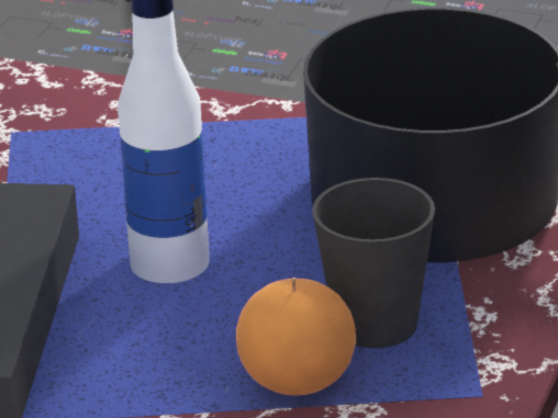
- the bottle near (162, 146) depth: 6.2 ft
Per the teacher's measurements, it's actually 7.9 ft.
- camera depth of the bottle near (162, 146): 7.9 ft
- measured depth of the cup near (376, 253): 7.6 ft
